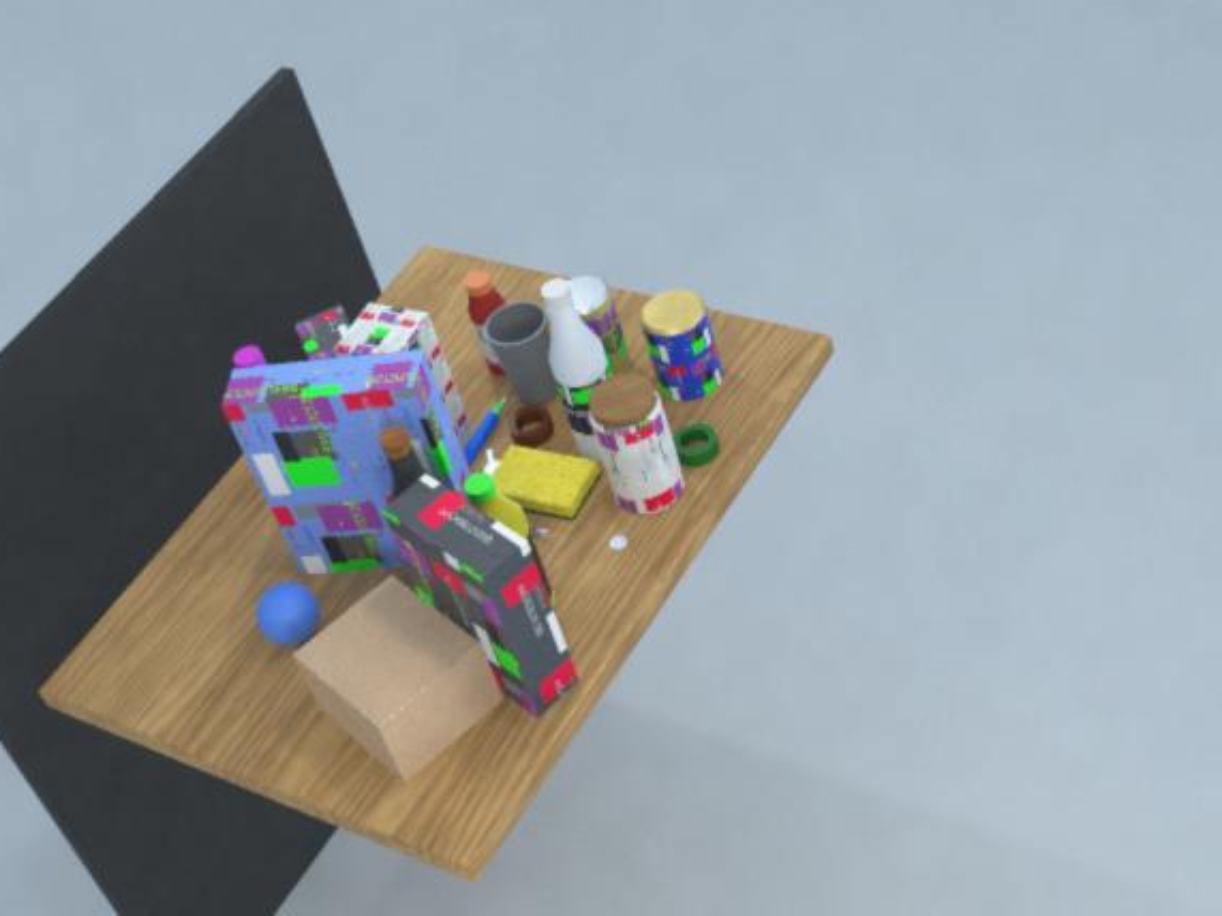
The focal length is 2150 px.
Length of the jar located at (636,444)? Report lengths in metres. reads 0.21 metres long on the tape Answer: 0.21
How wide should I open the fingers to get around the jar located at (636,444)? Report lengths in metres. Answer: 0.1
